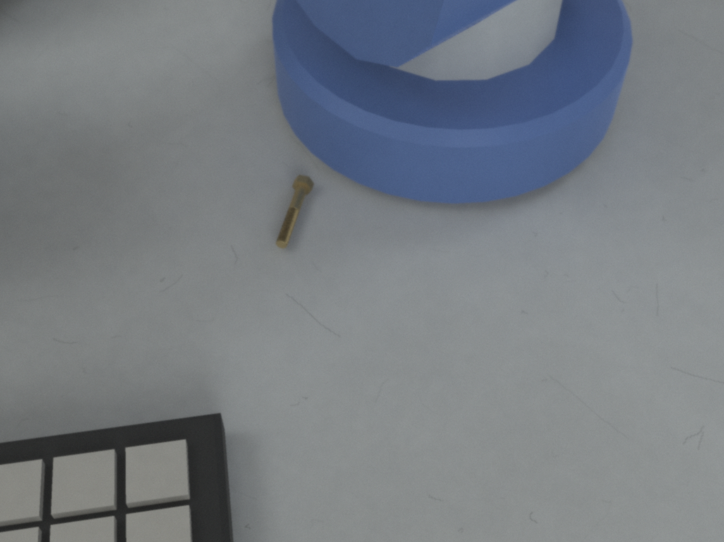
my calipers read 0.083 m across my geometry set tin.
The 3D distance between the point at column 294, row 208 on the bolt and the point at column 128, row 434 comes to 0.099 m.
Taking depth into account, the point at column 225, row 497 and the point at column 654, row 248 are 0.165 m apart.
